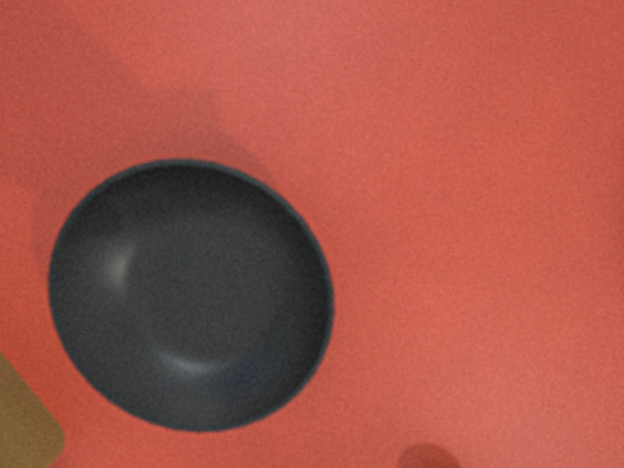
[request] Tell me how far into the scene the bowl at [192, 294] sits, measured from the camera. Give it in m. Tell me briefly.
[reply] Somewhere near 0.259 m.
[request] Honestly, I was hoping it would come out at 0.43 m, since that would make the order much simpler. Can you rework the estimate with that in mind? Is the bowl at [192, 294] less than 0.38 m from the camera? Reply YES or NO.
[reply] YES
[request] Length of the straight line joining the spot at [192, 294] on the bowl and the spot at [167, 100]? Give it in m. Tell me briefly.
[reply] Estimated: 0.107 m.
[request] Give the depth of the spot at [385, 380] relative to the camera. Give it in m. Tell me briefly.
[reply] It's 0.27 m away.
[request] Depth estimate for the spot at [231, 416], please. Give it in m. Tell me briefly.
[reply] Somewhere near 0.242 m.
